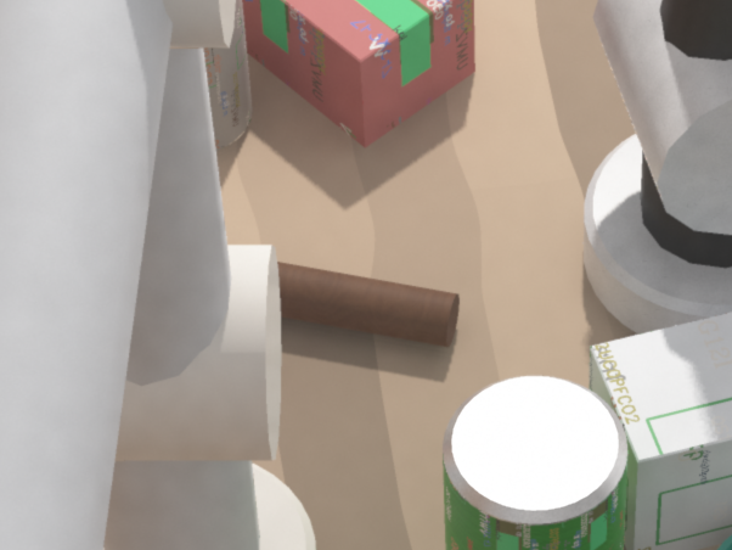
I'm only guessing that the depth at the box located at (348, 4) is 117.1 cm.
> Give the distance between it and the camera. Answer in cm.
153 cm
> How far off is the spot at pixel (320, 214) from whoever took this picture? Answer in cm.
152.7 cm
